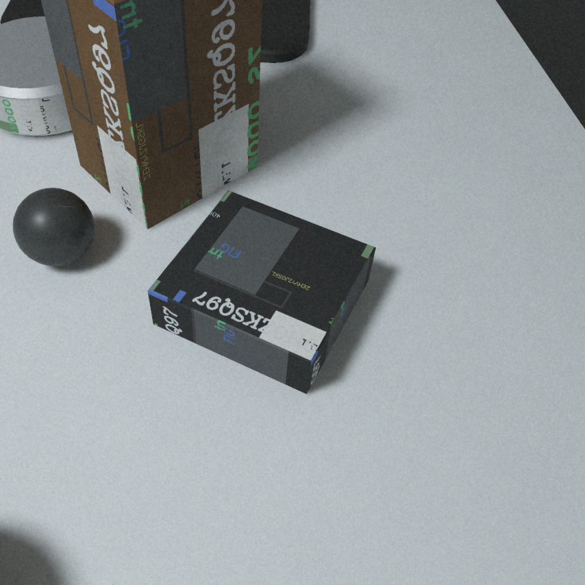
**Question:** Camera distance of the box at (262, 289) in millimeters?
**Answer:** 321 mm

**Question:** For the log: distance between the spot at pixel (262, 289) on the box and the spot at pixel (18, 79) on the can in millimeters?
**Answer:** 206 mm

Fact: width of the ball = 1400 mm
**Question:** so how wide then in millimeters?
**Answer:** 1400 mm can't be right. It looks like about 38 mm.

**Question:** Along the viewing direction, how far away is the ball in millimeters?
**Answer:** 331 mm

